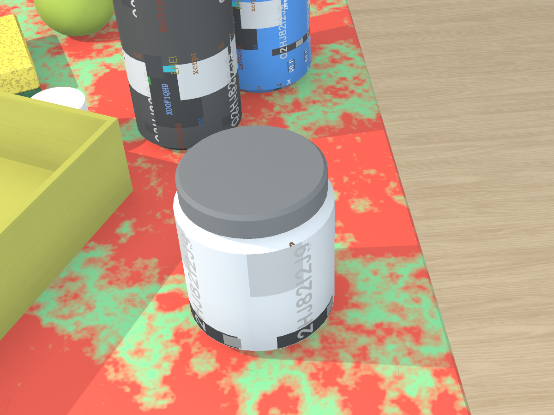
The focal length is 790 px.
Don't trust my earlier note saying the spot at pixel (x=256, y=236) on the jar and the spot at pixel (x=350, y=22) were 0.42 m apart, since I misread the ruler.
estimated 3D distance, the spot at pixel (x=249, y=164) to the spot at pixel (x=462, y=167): 1.325 m.
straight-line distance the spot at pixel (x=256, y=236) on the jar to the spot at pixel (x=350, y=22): 0.384 m.
